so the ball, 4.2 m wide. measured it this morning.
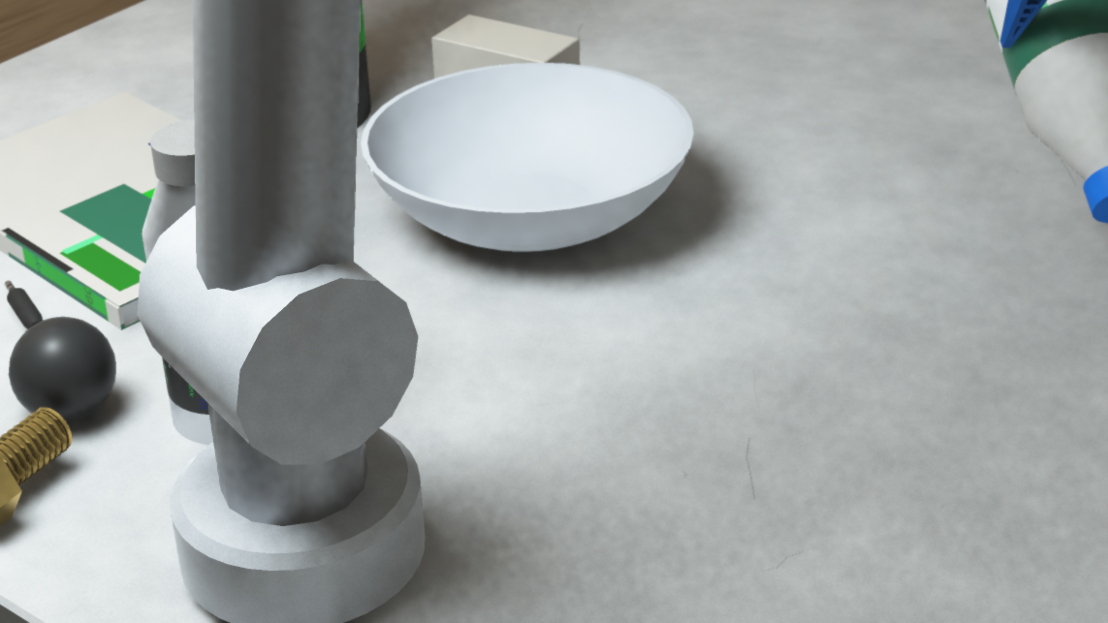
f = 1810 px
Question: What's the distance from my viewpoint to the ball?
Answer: 71.3 cm

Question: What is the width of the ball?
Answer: 4.2 m can't be right. It looks like about 4.2 cm.

